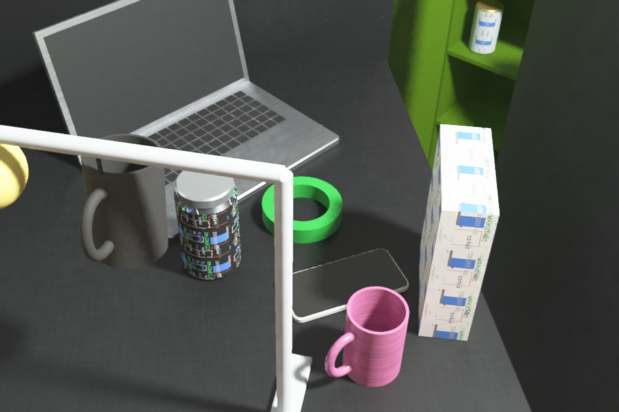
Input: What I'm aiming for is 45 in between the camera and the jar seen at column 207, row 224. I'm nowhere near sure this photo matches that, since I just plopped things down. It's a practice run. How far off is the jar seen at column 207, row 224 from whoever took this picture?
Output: Around 35.4 in
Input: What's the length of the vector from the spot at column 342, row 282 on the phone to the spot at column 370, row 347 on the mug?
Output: Around 6.3 in
